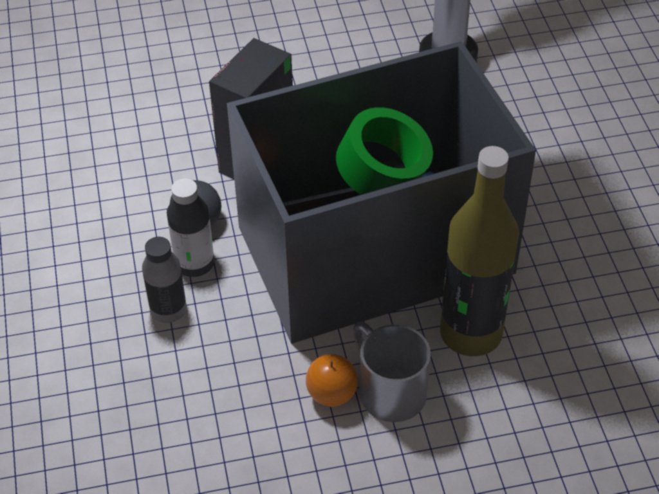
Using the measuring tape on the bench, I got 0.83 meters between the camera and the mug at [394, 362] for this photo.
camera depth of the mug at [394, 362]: 0.83 meters
